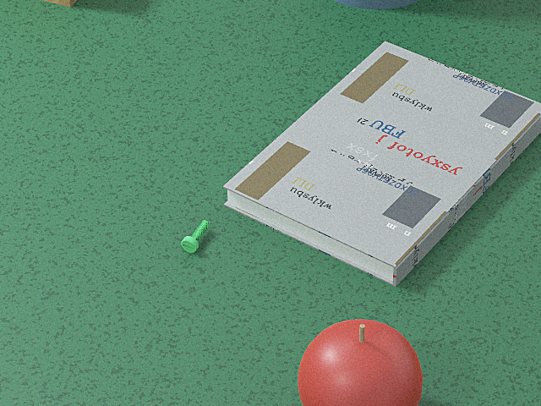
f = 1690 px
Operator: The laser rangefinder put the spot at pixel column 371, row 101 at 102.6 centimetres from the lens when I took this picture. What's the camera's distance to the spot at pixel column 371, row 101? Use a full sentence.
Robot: Seen from the camera, the spot at pixel column 371, row 101 lies at a depth of 102.6 centimetres.
